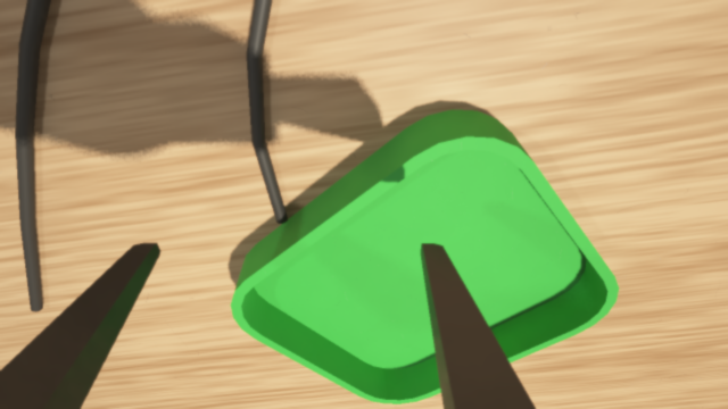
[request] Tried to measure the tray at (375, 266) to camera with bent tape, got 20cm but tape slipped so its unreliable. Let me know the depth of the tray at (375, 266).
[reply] About 20.2cm.
